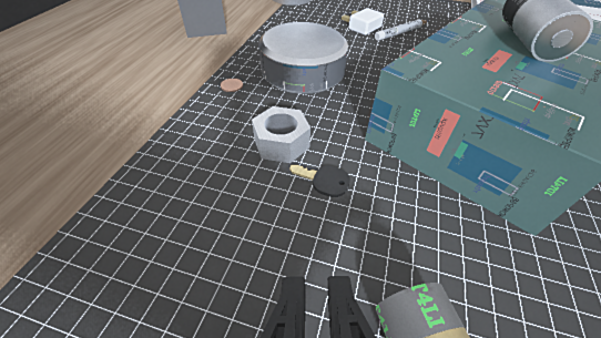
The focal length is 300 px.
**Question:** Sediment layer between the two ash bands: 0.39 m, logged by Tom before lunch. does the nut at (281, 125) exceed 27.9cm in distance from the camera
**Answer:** No.

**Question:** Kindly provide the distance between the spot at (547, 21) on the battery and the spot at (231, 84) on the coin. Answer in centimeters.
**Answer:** Around 24.5cm.

